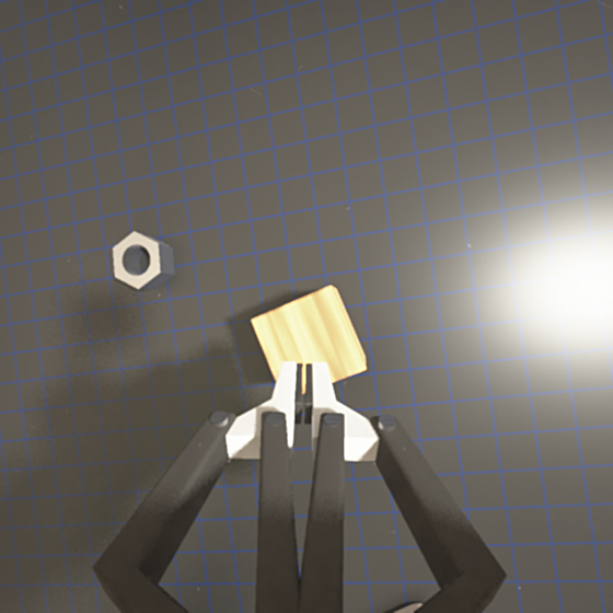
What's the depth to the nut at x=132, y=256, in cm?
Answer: roughly 22.3 centimetres
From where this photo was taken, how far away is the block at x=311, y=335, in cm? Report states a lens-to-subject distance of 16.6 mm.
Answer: About 16.6 centimetres, going by the photo. Is 16.6 mm a typo?
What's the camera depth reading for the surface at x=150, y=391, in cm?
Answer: roughly 23 centimetres
